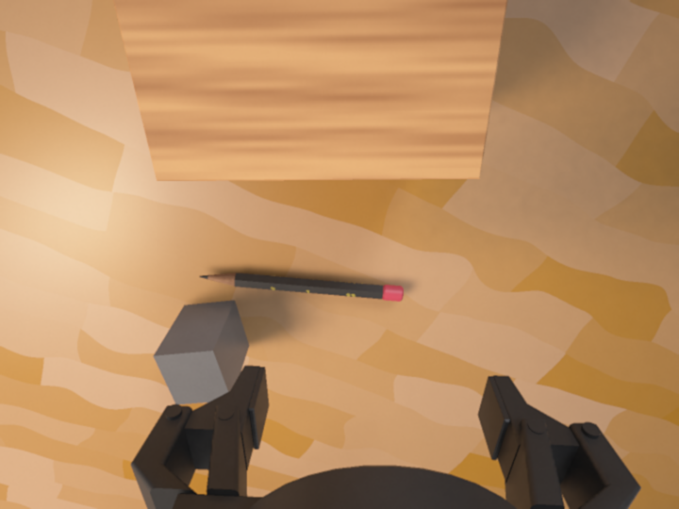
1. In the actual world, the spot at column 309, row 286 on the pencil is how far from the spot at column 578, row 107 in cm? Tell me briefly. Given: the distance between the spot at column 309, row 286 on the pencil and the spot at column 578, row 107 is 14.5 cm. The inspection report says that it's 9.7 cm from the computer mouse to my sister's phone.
Based on your figure, 14.5 cm.
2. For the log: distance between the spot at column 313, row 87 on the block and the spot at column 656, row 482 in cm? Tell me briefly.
36.4 cm
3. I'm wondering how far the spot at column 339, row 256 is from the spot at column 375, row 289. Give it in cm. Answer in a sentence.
It comes to 2.5 cm.
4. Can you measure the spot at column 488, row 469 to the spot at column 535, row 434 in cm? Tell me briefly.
21.4 cm
